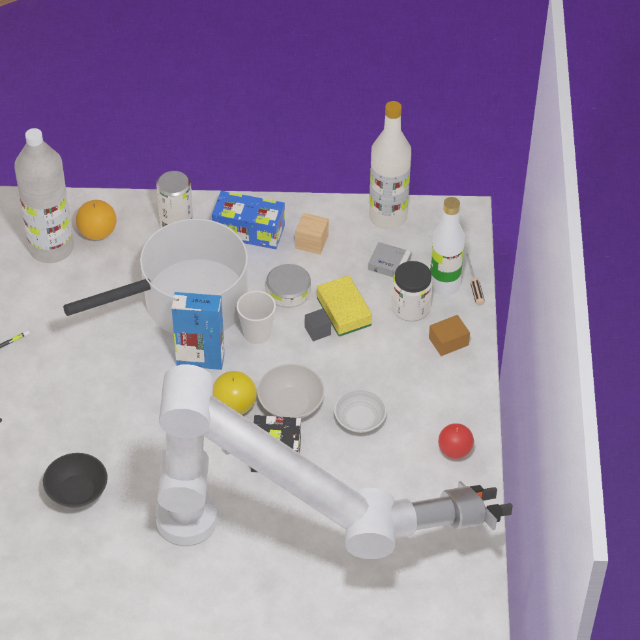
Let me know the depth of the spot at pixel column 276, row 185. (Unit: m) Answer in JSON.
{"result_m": 4.8}
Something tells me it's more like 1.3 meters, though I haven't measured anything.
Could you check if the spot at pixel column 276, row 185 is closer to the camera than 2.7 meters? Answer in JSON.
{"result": false}
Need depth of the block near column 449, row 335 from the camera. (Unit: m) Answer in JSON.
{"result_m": 3.6}
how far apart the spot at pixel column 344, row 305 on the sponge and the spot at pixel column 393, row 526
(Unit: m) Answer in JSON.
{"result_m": 0.6}
